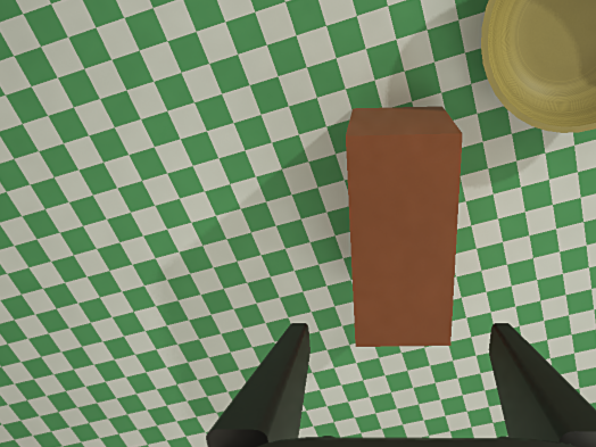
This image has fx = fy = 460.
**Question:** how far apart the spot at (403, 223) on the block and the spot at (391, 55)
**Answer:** It comes to 9.1 cm.

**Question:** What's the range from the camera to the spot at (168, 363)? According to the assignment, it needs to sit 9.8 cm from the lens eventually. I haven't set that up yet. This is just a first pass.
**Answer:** 33.4 cm.

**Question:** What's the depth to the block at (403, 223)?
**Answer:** Close to 19.9 cm.

